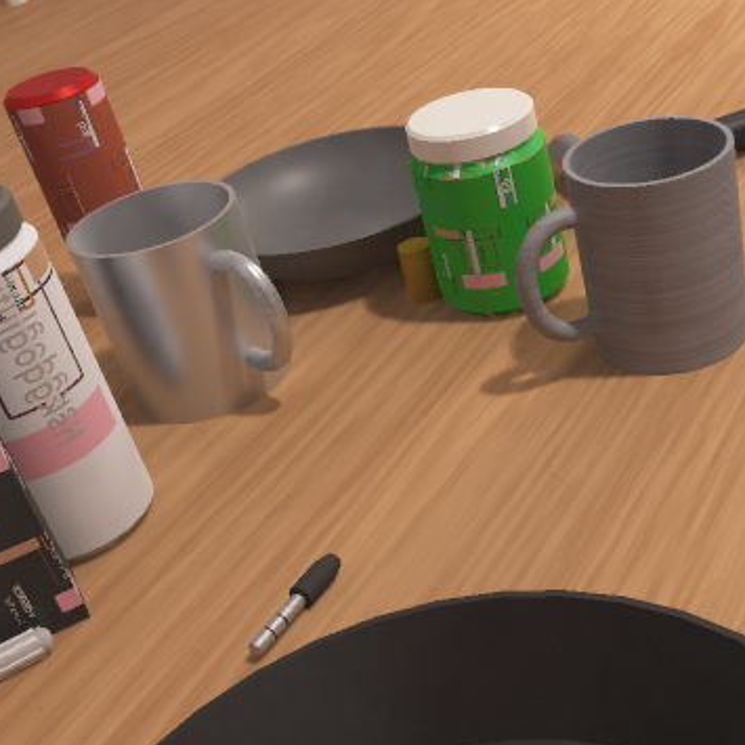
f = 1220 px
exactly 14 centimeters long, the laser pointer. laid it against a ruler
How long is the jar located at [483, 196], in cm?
approx. 11.4 centimeters
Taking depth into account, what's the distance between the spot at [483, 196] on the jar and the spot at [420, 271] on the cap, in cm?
approx. 7.6 centimeters
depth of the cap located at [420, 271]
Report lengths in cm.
approx. 65.7 centimeters
